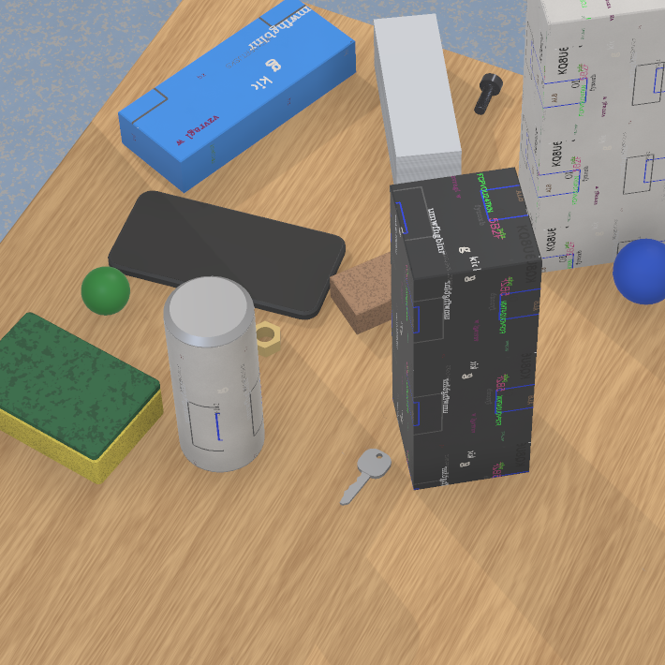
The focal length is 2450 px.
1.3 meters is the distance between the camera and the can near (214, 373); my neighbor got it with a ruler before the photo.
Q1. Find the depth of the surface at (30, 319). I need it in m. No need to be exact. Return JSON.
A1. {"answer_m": 1.4}

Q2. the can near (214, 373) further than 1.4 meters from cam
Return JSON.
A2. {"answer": false}

